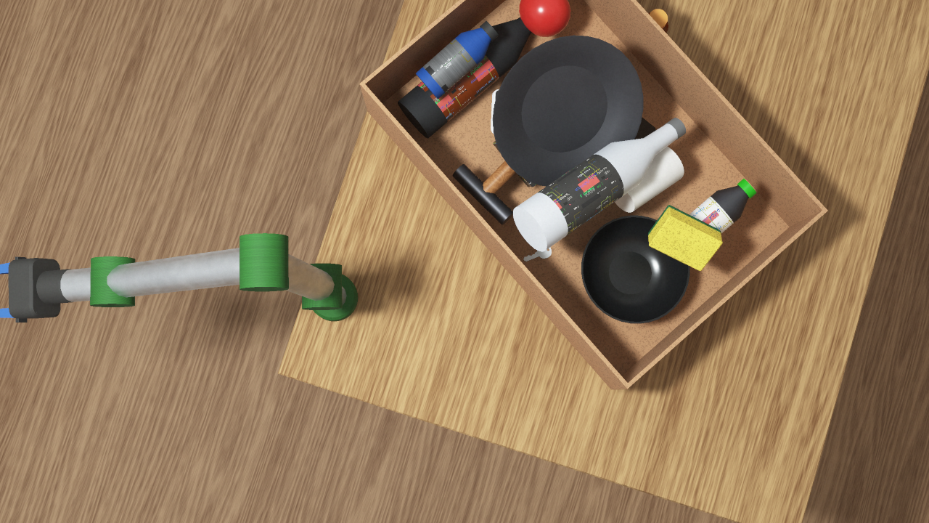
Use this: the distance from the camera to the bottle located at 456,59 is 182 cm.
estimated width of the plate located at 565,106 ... 24 cm
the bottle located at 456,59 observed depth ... 182 cm
